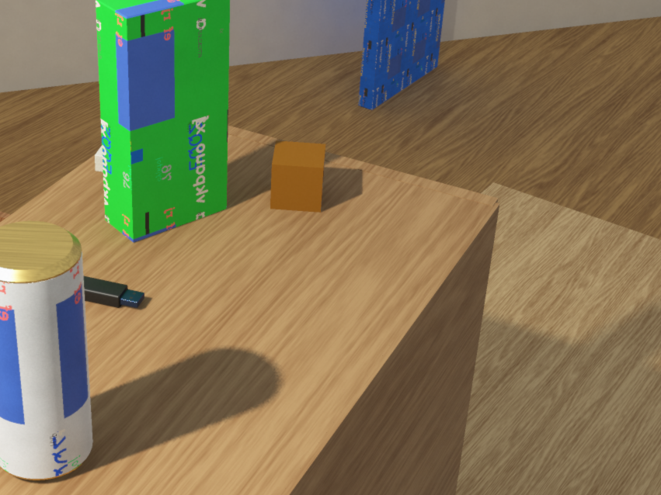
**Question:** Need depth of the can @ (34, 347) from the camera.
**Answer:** approximately 0.602 m

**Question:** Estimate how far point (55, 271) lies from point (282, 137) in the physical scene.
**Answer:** approximately 3.196 m

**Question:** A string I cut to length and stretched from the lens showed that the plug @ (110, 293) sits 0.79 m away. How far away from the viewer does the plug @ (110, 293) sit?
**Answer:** 0.79 m

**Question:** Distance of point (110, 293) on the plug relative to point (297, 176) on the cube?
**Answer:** approximately 0.177 m

